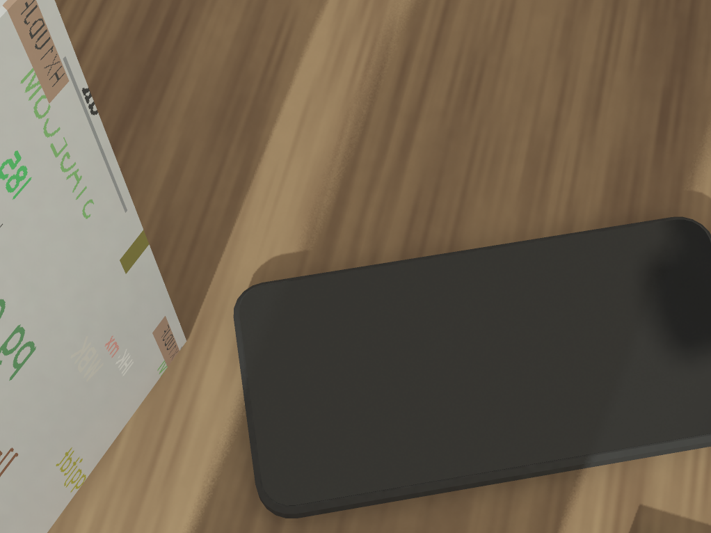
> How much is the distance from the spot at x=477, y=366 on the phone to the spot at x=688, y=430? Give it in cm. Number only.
6.3
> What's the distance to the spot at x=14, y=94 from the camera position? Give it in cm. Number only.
20.2
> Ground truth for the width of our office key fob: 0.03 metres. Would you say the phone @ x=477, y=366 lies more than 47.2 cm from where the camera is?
No
